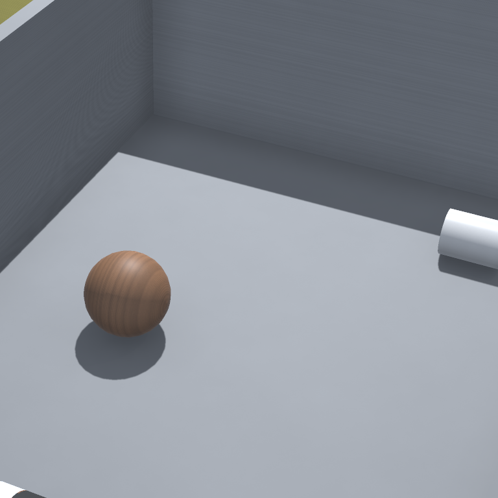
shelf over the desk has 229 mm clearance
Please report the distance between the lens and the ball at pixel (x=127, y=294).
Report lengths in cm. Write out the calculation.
Actual size ≈ 5.5 cm
Opposite edges: (96, 324), (157, 263)
Size in the image = sqrt((157 - 96)^2 + (324 - 263)^2) = 86 px
Focal length ≈ 1190 px
Distance from the camera = focal length * actual size / size in the image = 1190 * 5.5 / 86 = 76.1 cm
